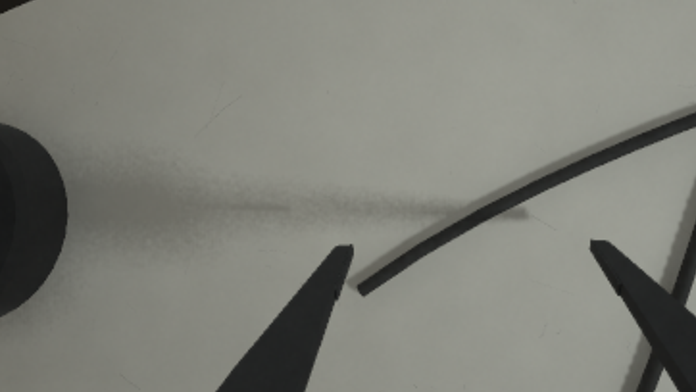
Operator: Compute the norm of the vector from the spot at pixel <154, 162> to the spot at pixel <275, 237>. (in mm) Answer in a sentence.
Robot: The direct distance between the spot at pixel <154, 162> and the spot at pixel <275, 237> works out to 65mm.
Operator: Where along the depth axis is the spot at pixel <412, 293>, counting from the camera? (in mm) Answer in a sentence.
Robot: The spot at pixel <412, 293> has a depth from the camera of 187mm.
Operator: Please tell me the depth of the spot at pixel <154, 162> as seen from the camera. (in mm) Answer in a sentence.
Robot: Relative to the camera, the spot at pixel <154, 162> sits at a depth of 220mm.
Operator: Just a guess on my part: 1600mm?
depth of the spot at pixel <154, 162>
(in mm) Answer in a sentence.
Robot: The spot at pixel <154, 162> sits 220mm from the camera.
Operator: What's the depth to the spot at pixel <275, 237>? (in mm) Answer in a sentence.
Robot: The depth at the spot at pixel <275, 237> is 204mm.
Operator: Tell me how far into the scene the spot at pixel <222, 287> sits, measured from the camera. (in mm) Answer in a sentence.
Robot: Relative to the camera, the spot at pixel <222, 287> sits at a depth of 211mm.
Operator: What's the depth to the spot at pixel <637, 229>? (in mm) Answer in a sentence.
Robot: The distance between the lens and the spot at pixel <637, 229> is 160mm.
